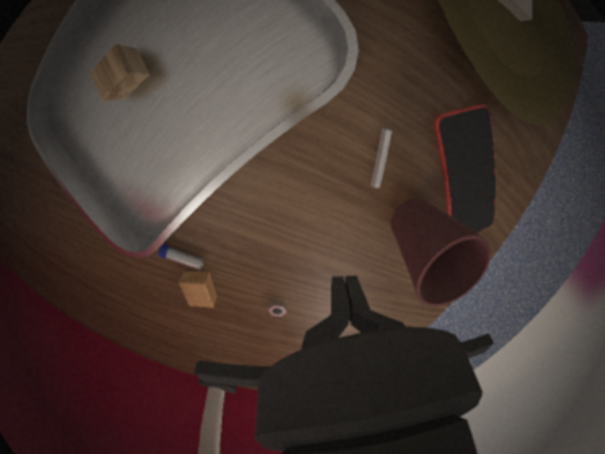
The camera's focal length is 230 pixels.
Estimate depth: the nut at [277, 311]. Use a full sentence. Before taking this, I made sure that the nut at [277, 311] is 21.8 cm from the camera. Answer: The range from the camera to the nut at [277, 311] is 21.8 cm.
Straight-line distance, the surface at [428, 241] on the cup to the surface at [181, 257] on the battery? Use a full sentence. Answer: From the surface at [428, 241] on the cup to the surface at [181, 257] on the battery it is 18.5 cm.
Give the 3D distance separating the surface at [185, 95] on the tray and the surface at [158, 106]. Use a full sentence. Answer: In the real scene, the surface at [185, 95] on the tray and the surface at [158, 106] are separated by 2.2 cm, point to point.
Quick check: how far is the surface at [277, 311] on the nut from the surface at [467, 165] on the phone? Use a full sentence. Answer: Between the surface at [277, 311] on the nut and the surface at [467, 165] on the phone, the distance is 21.9 cm.
